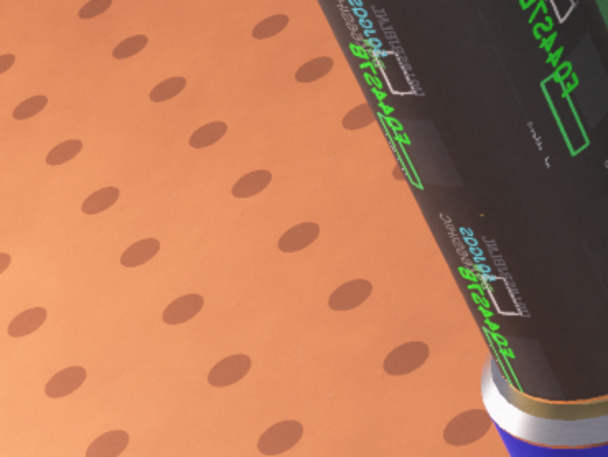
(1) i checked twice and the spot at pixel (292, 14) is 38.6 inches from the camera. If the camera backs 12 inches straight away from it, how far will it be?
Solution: 50.6 inches
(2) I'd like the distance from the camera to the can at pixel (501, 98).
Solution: 16.4 inches
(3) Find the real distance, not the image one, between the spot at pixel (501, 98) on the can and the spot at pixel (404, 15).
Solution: 0.8 inches
